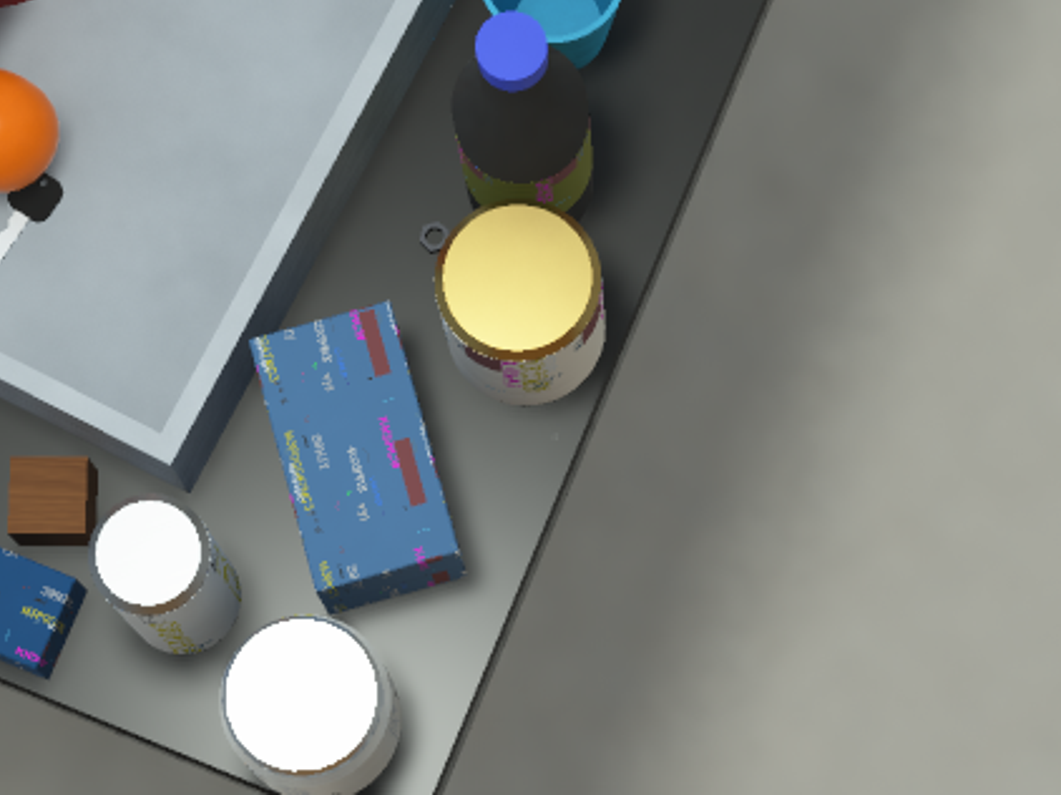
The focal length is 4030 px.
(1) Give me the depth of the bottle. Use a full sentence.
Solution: Measured from the camera, the bottle is 173 centimetres away.
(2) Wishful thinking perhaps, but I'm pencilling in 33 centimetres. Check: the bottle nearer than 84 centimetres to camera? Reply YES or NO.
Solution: NO
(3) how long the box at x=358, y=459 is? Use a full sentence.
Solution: The span of the box at x=358, y=459 along its longest direction is 13 centimetres.
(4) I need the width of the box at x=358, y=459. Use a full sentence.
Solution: Width-wise, the box at x=358, y=459 comes in at 6 centimetres.
